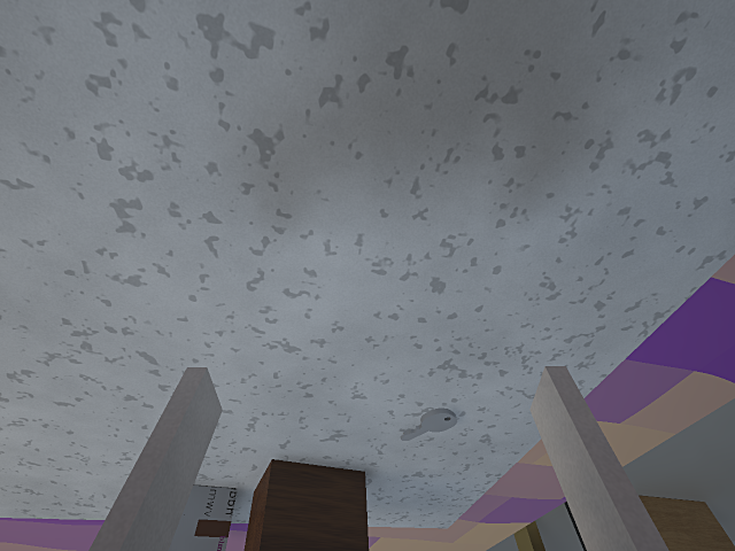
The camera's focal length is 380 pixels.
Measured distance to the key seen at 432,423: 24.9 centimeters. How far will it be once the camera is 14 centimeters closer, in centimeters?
10.9 centimeters.

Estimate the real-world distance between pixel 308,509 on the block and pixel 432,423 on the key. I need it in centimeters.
Approximately 10.6 centimeters.

